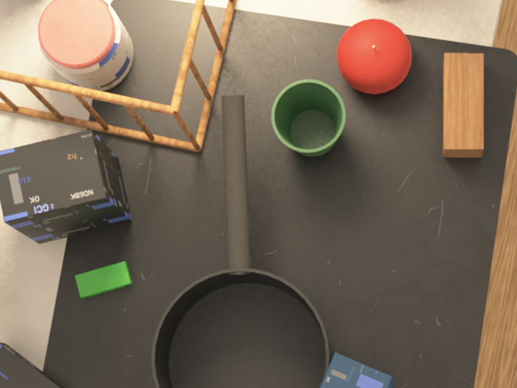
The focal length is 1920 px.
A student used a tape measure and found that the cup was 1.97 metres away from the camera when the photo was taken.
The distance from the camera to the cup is 1.97 metres.
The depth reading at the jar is 1.87 metres.
